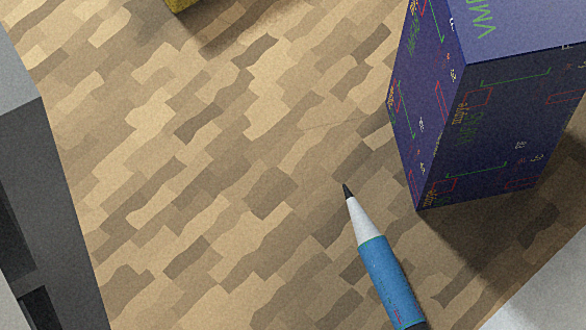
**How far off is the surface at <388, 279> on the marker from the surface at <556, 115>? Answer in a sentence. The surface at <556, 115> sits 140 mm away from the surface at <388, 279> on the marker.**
Taking depth into account, the surface at <388, 279> on the marker and the surface at <556, 115> are 140 mm apart.

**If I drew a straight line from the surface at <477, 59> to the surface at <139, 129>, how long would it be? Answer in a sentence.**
Going straight from the surface at <477, 59> to the surface at <139, 129> covers 270 mm.

